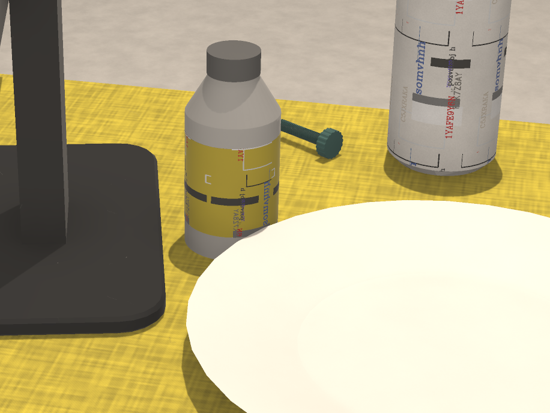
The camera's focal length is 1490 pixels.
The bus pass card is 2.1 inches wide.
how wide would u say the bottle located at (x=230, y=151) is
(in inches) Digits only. 2.1
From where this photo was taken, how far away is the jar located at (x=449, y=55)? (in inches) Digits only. 35.5
